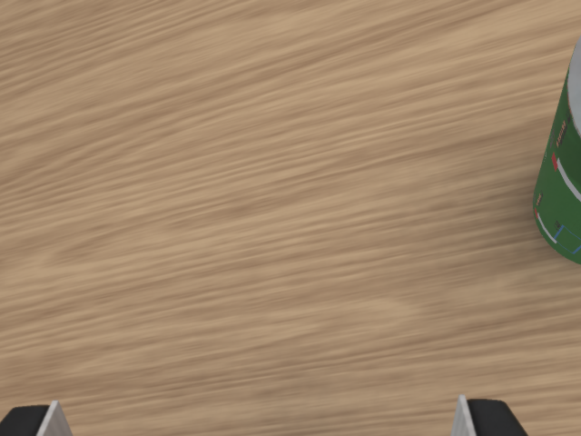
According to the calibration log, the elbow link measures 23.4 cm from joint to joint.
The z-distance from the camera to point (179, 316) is 28.5 cm.
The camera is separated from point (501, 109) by 24.7 cm.
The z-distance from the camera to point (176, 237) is 29.4 cm.
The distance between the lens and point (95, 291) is 30.5 cm.
